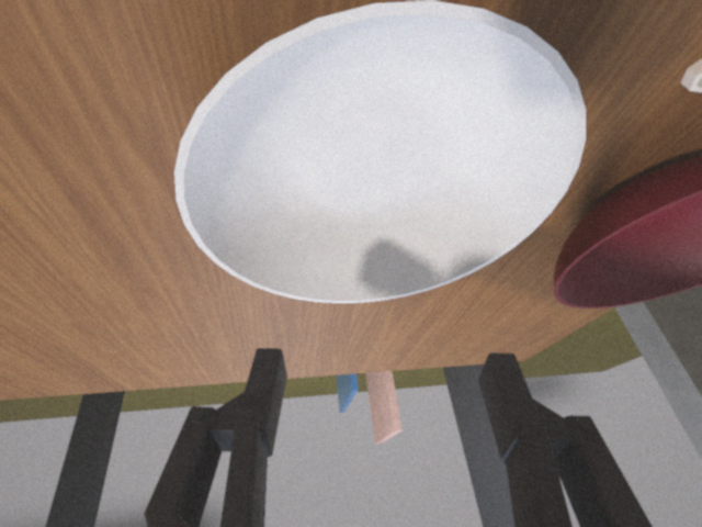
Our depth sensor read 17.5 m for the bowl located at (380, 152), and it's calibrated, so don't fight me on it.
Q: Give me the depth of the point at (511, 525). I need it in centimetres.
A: Roughly 203.1 centimeters from the viewpoint.
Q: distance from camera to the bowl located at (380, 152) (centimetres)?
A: I think there's been a mix-up: it looks like 17.5 centimeters, not 17.5 m.
